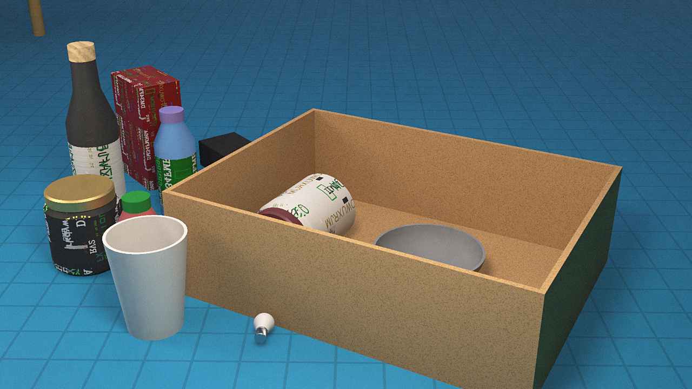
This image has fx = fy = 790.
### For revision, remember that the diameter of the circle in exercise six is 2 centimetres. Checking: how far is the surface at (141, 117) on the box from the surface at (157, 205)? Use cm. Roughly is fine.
The straight-line distance between the surface at (141, 117) on the box and the surface at (157, 205) is 12 centimetres.

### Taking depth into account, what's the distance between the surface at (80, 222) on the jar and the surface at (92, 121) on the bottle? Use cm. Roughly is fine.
Taking depth into account, the surface at (80, 222) on the jar and the surface at (92, 121) on the bottle are 13 centimetres apart.

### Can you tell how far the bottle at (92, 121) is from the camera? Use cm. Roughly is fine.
The camera depth at the bottle at (92, 121) is 93 centimetres.

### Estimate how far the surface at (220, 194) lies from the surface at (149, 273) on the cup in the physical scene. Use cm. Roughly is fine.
Measured in 3D, the distance from the surface at (149, 273) on the cup to the surface at (220, 194) is 18 centimetres.

